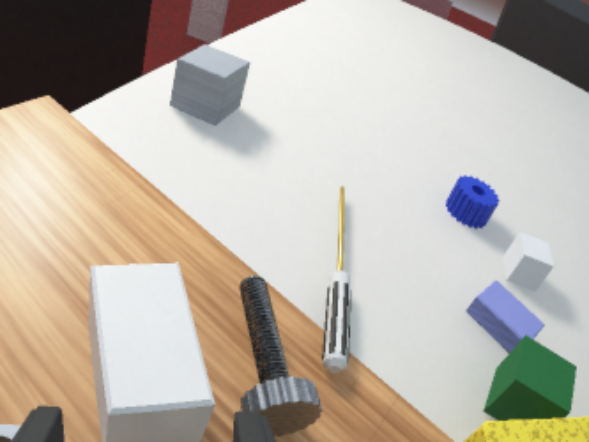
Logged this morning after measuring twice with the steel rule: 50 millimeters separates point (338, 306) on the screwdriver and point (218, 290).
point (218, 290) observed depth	223 millimeters
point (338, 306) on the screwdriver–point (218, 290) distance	50 millimeters
